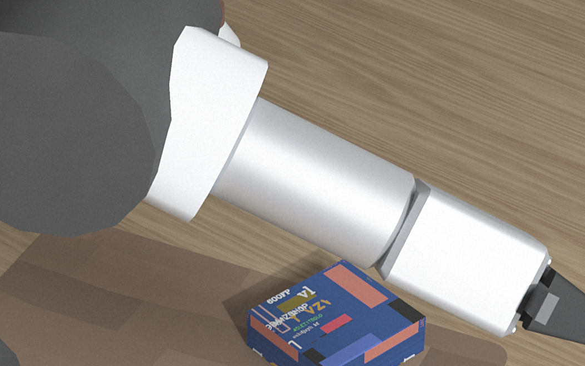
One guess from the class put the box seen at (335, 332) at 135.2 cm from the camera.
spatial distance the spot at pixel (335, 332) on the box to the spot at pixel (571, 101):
34.2 cm
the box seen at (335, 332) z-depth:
115.7 cm
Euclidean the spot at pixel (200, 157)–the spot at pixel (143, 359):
42.4 cm
